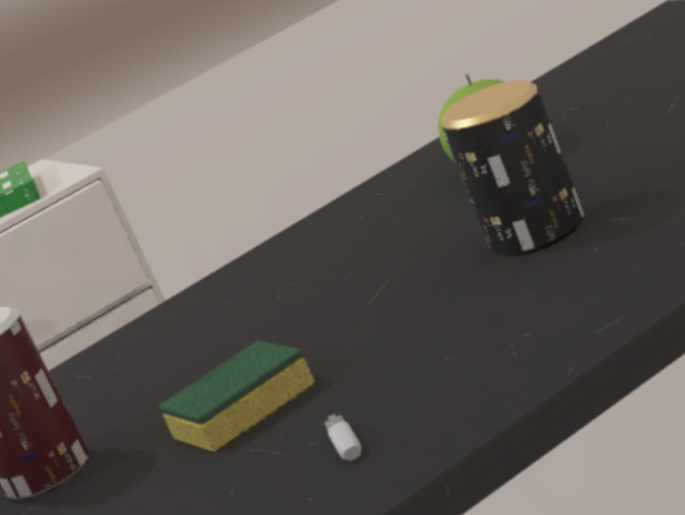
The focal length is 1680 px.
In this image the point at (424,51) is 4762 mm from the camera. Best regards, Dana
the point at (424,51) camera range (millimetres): 4762
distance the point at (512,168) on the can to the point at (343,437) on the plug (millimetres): 247
